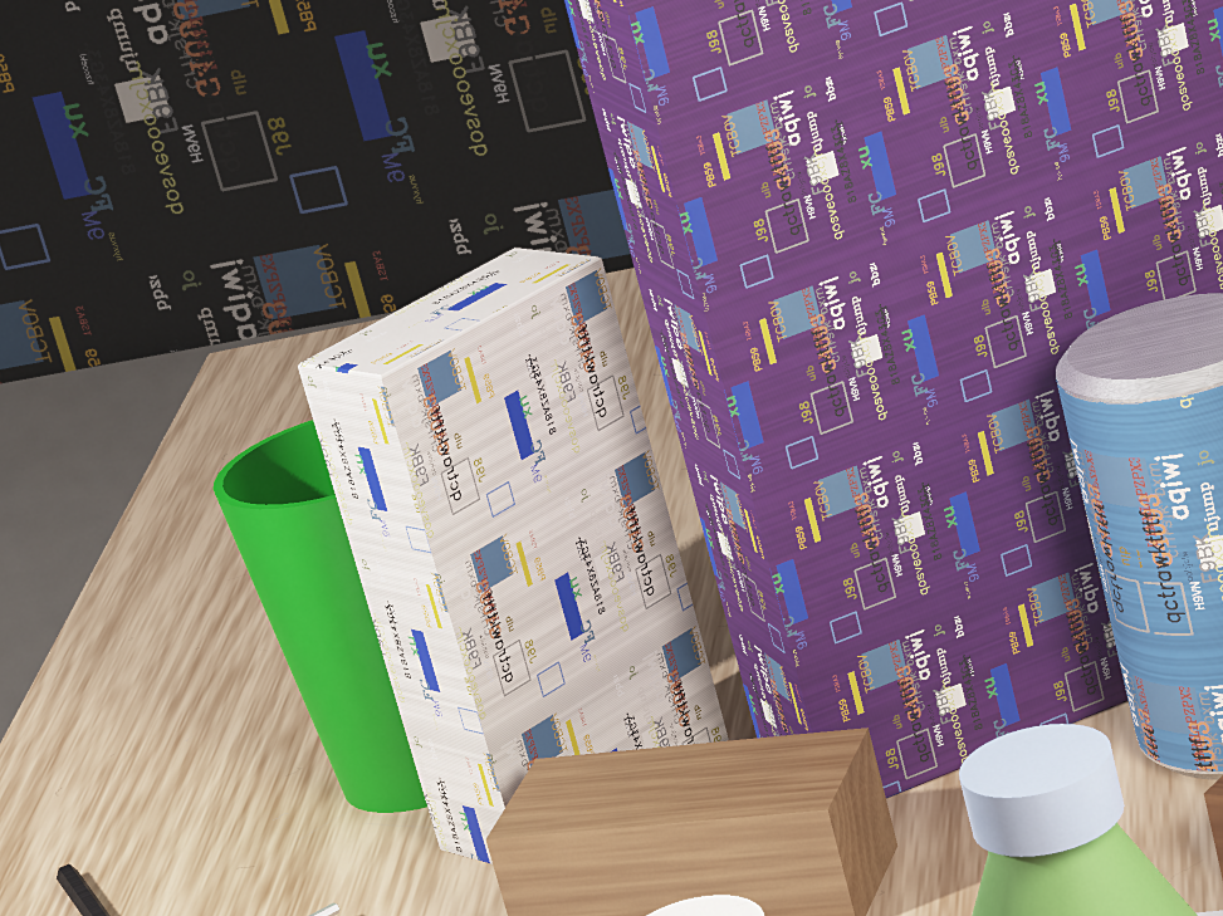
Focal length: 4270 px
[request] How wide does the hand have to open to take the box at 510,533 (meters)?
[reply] 0.09
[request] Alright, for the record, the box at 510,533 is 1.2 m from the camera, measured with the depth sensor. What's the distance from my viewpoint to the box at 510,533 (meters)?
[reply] 1.2
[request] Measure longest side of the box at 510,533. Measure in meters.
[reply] 0.14
